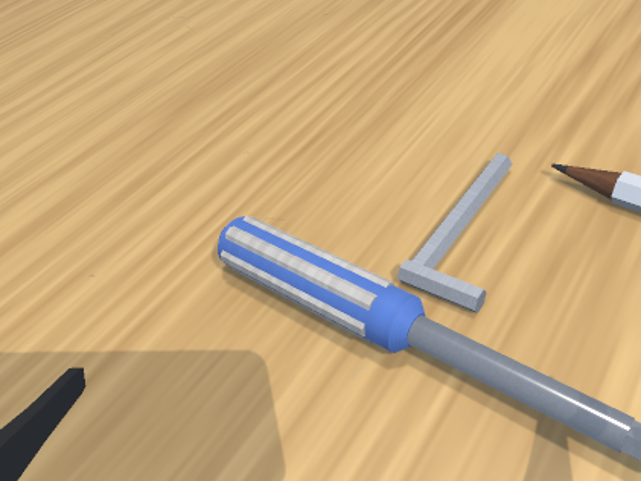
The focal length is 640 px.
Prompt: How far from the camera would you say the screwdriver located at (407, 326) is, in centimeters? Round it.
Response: 15cm.

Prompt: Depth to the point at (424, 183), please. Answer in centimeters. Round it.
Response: 20cm.

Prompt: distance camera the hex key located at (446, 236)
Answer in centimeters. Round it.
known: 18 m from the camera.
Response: That 18 m doesn't fit this picture. I'd estimate 18cm.

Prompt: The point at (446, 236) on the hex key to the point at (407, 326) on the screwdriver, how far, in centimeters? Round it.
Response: 4cm.

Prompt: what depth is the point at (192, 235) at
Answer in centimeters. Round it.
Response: 20cm.

